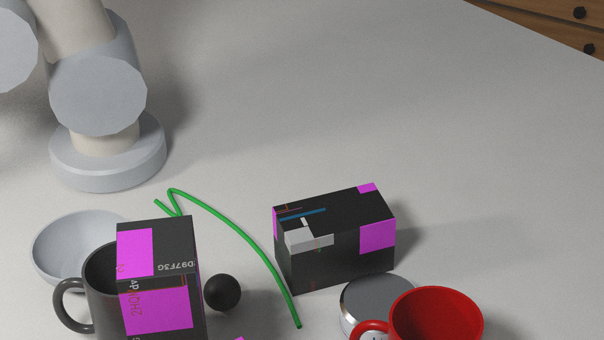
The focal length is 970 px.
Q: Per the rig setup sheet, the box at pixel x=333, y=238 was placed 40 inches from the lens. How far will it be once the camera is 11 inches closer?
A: 29 inches.
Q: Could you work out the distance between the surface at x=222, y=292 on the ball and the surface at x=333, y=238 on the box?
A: 5.1 inches.
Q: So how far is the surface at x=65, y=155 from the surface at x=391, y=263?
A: 16.8 inches.
